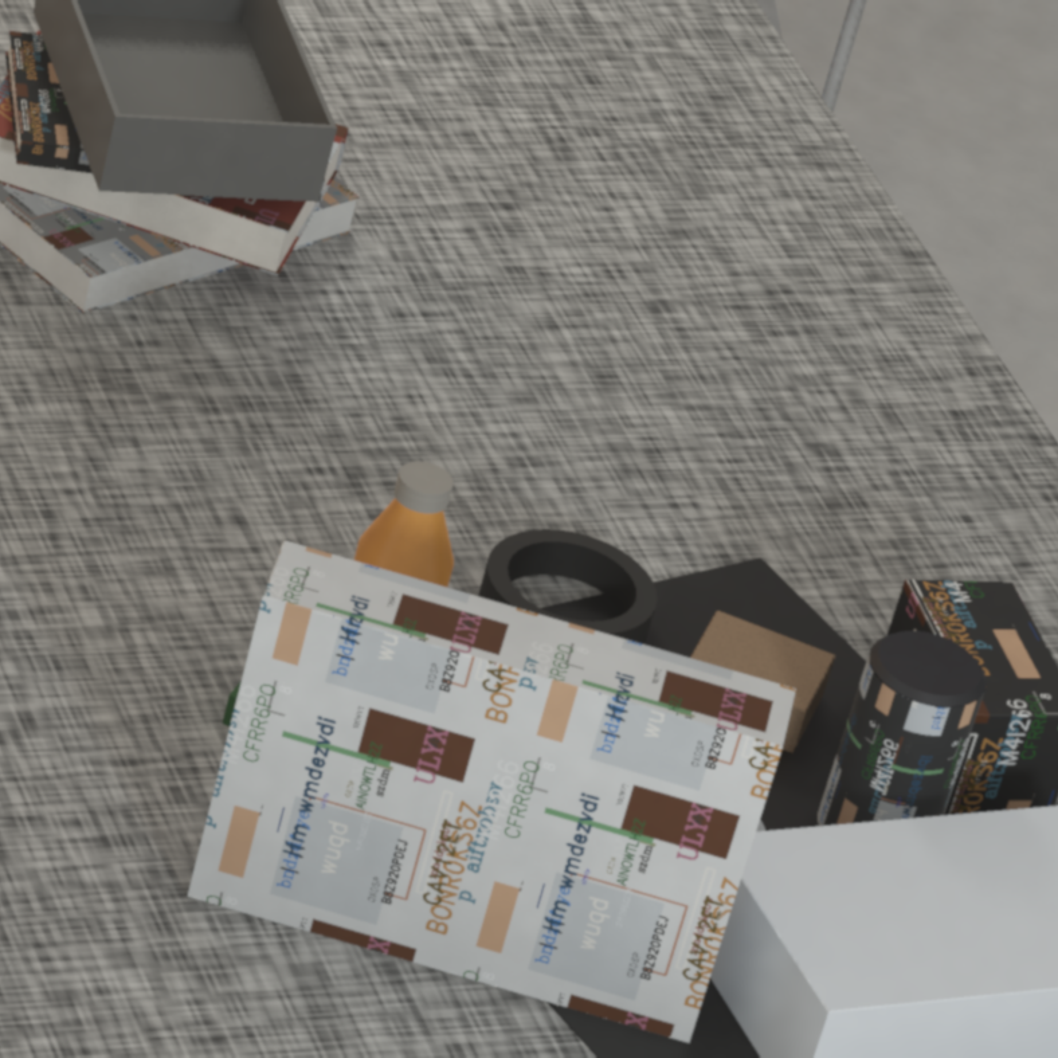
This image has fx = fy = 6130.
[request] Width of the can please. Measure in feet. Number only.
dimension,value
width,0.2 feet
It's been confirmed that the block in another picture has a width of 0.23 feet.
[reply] 0.2
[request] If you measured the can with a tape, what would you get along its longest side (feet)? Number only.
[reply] 0.3
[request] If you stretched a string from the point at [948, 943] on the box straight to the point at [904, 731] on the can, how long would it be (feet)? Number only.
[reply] 0.5
